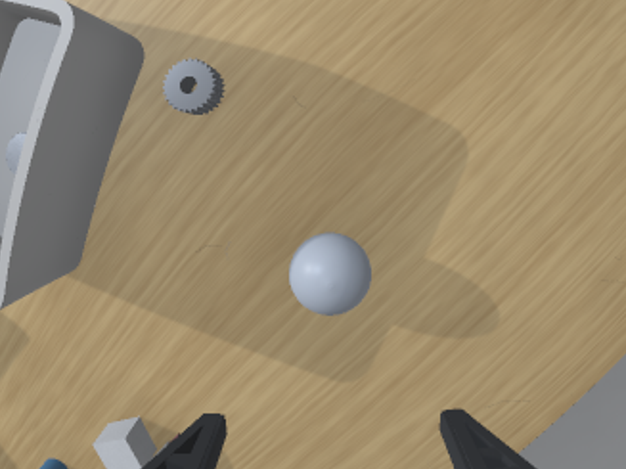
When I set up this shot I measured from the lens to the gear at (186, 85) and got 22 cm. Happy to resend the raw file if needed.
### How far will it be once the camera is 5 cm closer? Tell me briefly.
That comes to 17 cm.

